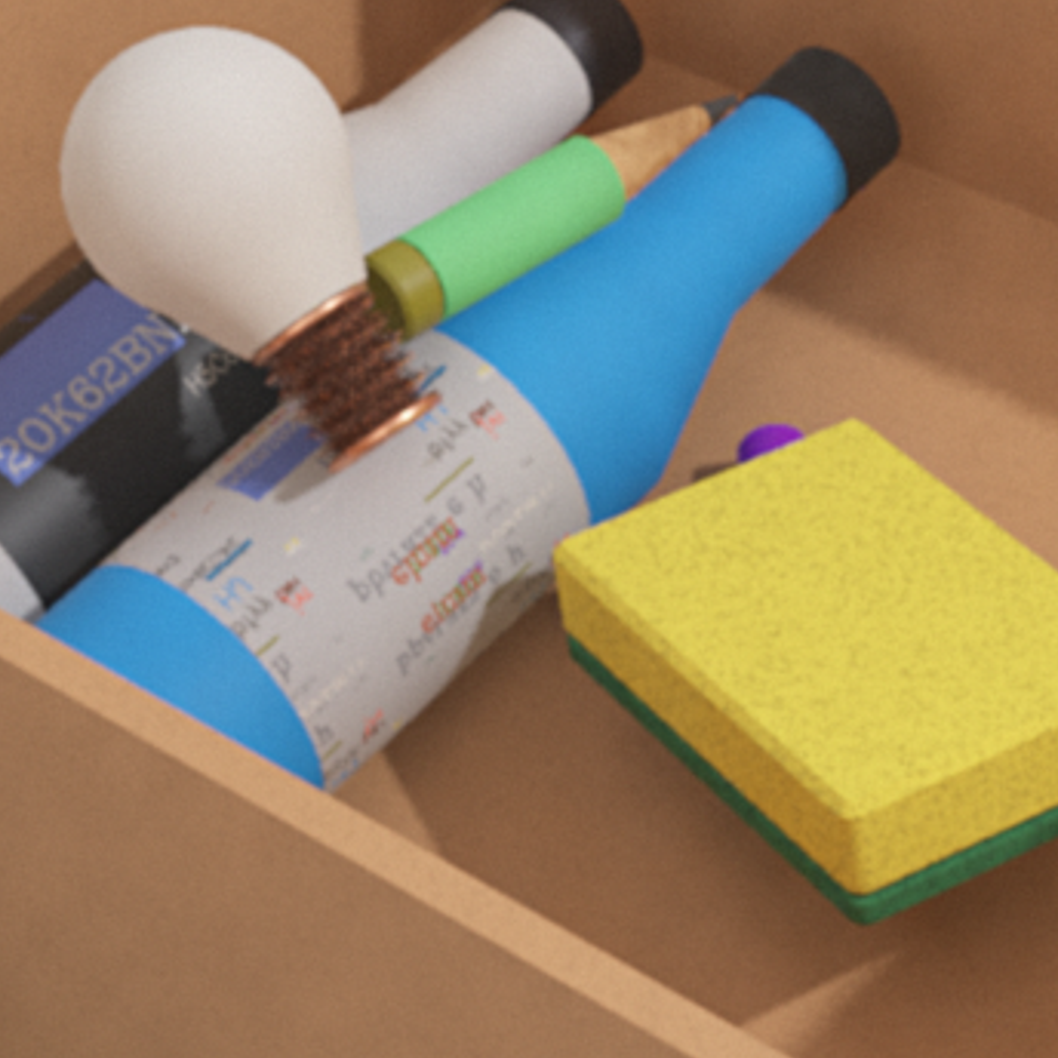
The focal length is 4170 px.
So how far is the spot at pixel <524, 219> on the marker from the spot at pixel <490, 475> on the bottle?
49 mm.
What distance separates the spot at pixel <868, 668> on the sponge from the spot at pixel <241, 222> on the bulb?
135 mm.
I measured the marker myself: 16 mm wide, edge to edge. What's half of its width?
8 mm.
